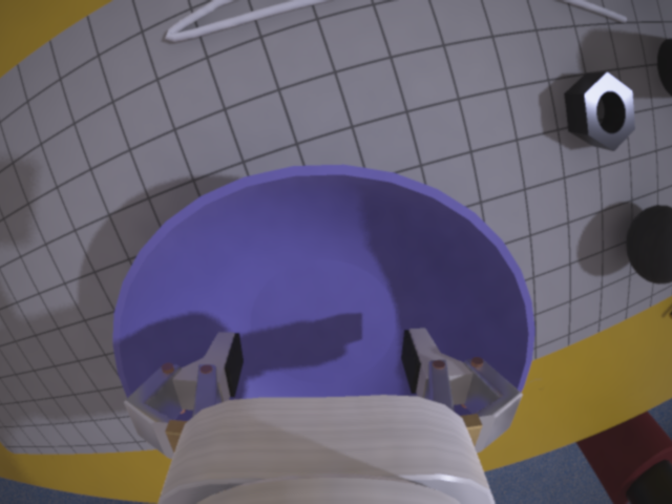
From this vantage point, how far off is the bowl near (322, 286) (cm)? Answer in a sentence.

The camera sees the bowl near (322, 286) at a depth of 17.6 centimeters.

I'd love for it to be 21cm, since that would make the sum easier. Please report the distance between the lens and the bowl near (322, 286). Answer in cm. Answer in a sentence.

The distance between the lens and the bowl near (322, 286) is 17.6 centimeters.

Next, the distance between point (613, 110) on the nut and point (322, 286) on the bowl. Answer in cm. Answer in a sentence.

The 3D distance between point (613, 110) on the nut and point (322, 286) on the bowl comes to 16.8 centimeters.

